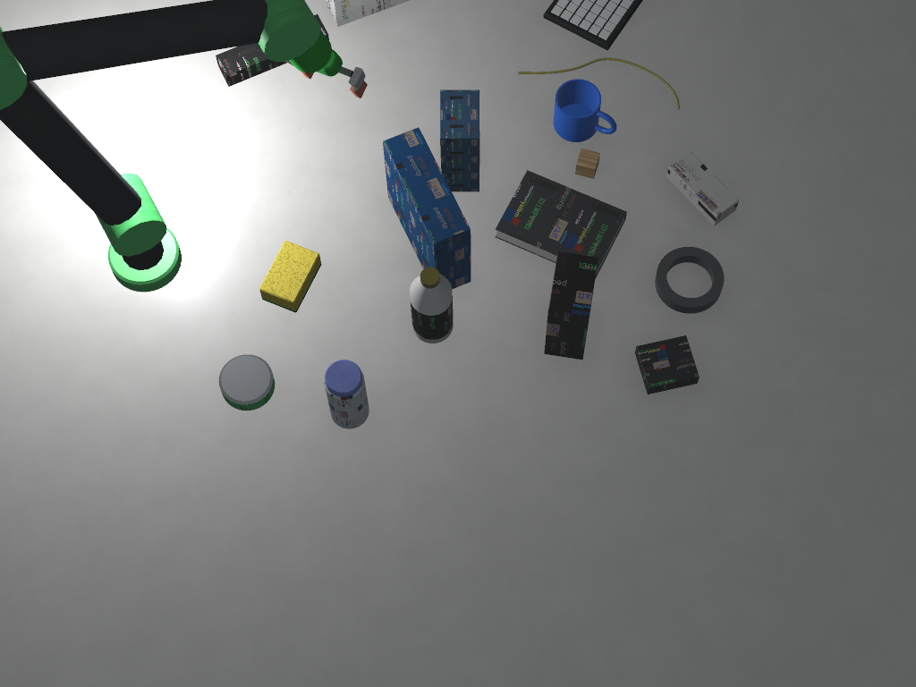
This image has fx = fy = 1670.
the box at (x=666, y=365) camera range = 9 ft
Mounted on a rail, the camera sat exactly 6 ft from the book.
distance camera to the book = 6 ft
